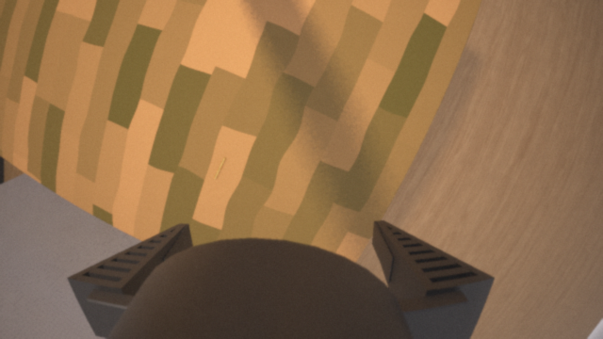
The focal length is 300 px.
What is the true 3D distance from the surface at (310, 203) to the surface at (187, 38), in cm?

Looks like 28.9 cm.

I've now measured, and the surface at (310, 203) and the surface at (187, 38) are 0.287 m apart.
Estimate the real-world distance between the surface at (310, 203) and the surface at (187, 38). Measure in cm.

No need to estimate: it's 28.7 cm.

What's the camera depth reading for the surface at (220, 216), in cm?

That's 41.9 cm.

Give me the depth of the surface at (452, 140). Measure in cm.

Depth: 126.4 cm.

